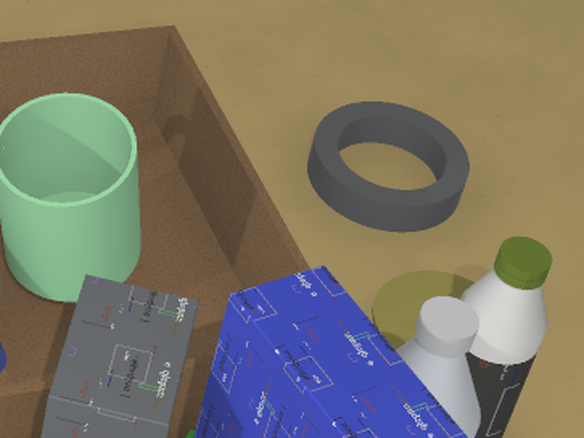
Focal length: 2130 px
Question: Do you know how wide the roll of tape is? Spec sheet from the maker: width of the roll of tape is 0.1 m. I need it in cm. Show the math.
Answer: Actual span = 10.0 cm (given)
There's nothing to calculate: the width is 10.0 cm.
